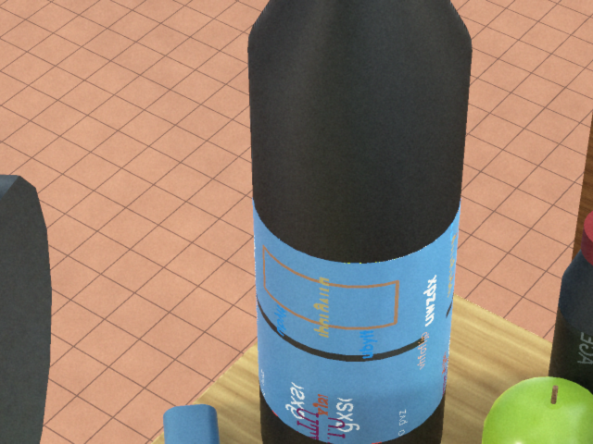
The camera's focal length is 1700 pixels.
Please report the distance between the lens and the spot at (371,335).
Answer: About 0.716 m
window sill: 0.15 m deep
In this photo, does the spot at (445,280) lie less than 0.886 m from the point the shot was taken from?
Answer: Yes
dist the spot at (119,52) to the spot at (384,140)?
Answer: About 1.966 m
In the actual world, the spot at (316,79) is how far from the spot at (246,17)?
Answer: About 2.02 m
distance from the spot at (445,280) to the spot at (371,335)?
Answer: About 0.04 m
